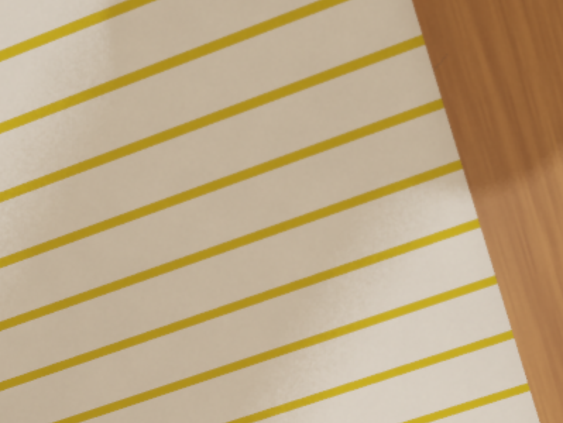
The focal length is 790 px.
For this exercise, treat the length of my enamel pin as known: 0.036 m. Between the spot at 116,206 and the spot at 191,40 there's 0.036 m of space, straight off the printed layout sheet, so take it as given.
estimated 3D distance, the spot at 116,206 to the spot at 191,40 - 0.036 m
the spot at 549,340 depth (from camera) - 0.155 m
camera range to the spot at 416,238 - 0.153 m
